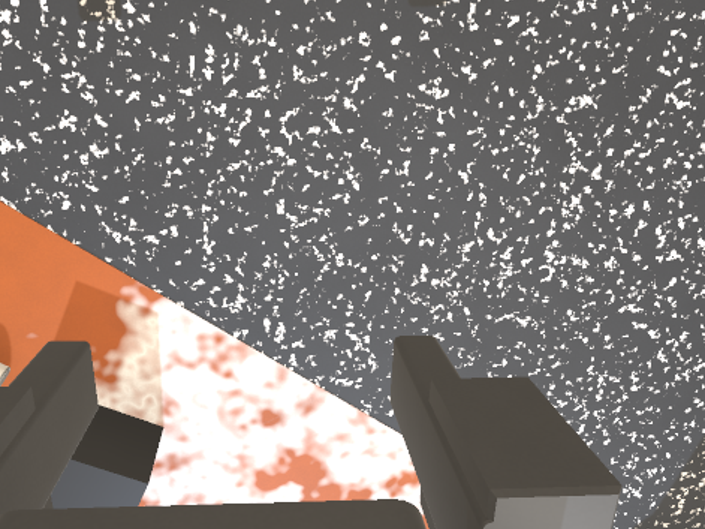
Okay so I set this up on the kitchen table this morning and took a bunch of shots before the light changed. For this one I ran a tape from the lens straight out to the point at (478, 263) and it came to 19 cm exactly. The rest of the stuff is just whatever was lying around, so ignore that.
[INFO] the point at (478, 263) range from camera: 19 cm
